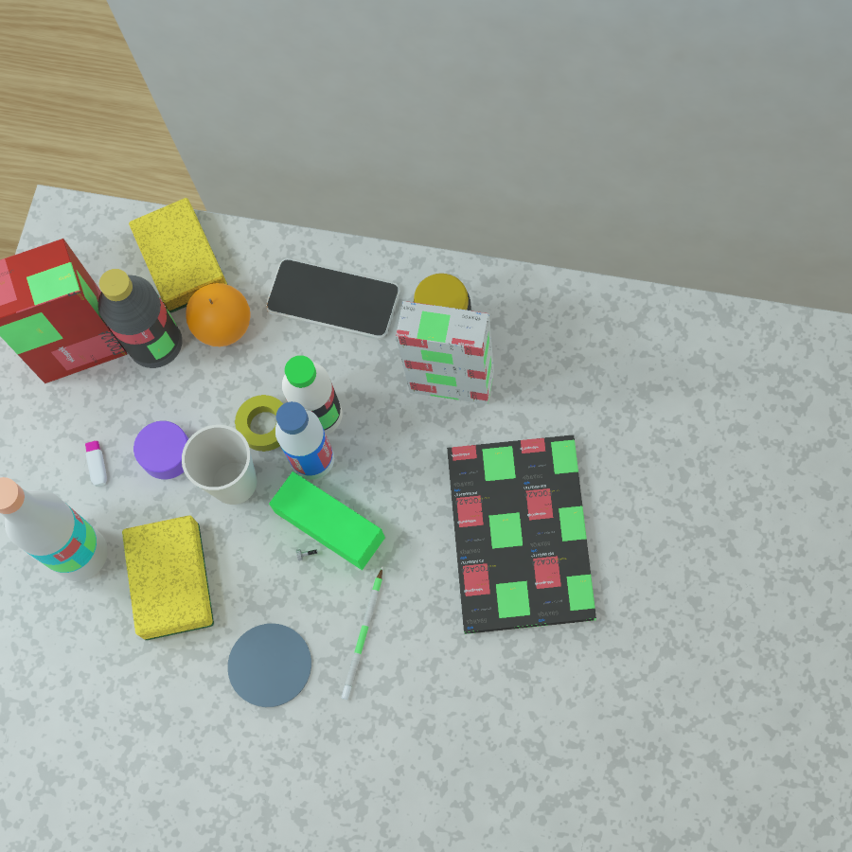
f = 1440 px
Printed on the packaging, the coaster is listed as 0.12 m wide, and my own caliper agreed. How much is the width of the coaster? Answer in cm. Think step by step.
Actual span = 12.0 cm (from the question)
Answer: 12.0 cm
